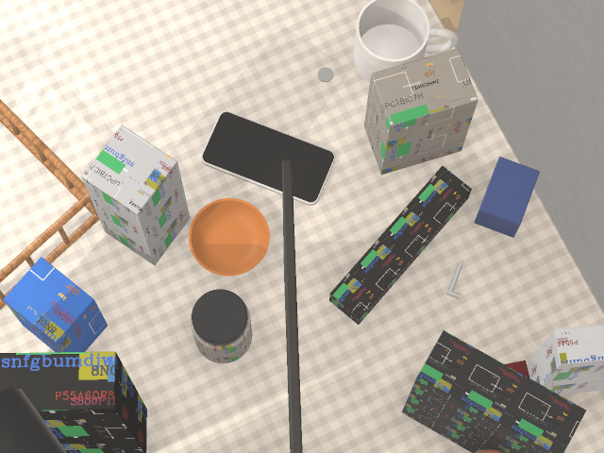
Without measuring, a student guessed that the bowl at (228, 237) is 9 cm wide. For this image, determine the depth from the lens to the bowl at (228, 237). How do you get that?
True size ≈ 9.3 cm
Edge pixels: (189, 237), (269, 237)
Size in pixels = 269 - 189 = 80 px
Focal length ≈ 1460 px
Distance = focal length · true size / size in pixels = 1460 · 9.3 / 80 = 169.7 cm
